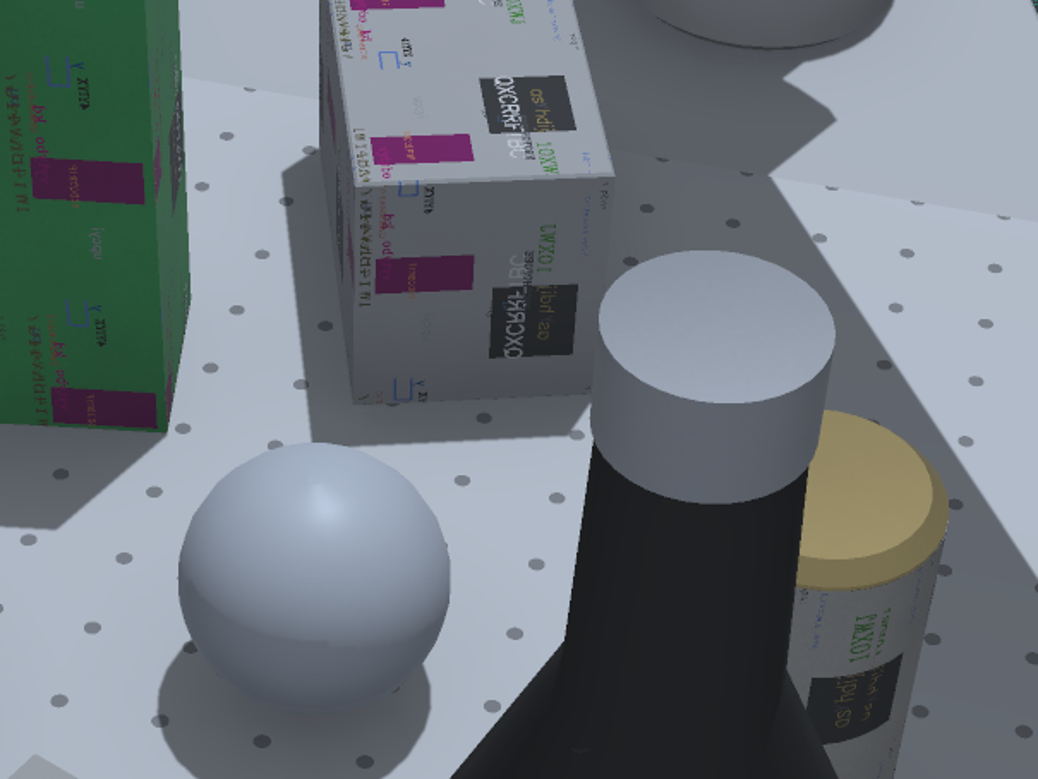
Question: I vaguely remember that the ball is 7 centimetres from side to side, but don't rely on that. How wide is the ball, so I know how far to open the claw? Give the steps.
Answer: Distance ≈ 69.4 cm
Edges: (179, 579), (450, 579)
Span in pixels = 450 − 179 = 271 px
Focal length ≈ 2890 px
Real span = distance × span in pixels / focal length = 69.4 × 271 / 2890 = 6.5 cm
